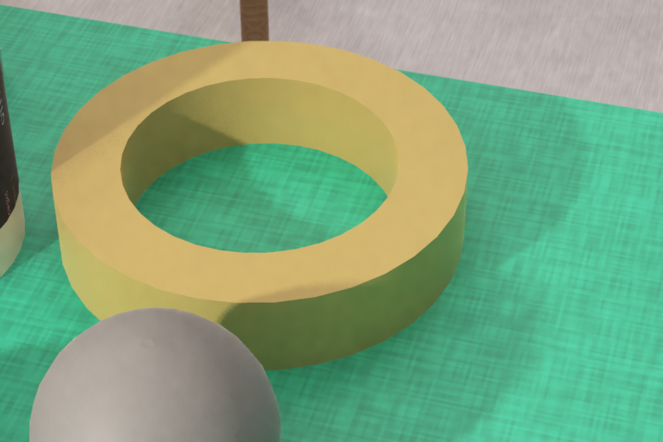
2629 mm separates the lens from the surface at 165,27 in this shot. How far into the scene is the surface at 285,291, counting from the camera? 602 mm.
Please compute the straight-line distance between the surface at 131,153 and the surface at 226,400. 179 mm.
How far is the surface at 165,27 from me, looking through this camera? 2629 mm.
